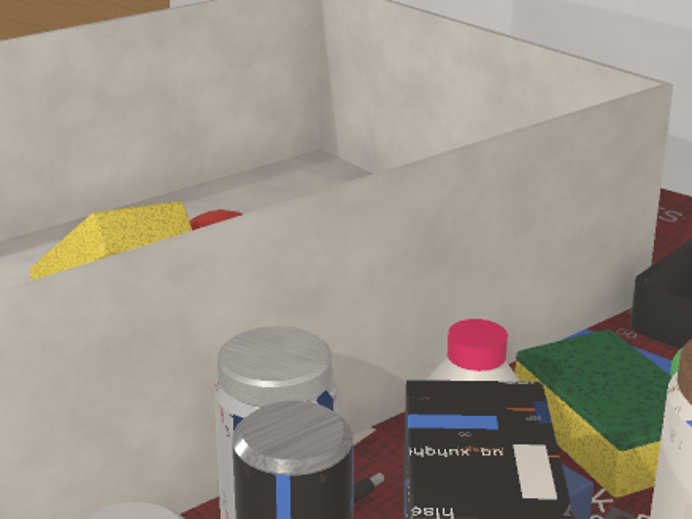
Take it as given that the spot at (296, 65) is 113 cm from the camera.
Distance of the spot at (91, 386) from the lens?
Depth: 61 cm.

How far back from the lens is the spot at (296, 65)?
That's 113 cm.

